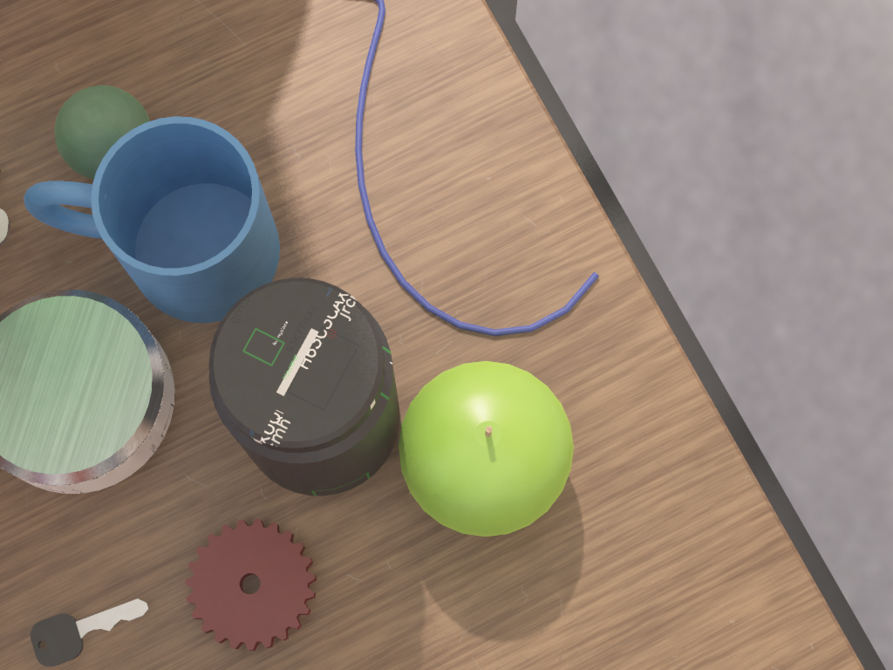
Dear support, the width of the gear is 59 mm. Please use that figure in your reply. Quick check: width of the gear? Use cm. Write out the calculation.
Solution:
Physical span = 5.9 cm (as stated)
Answer: 5.9 cm
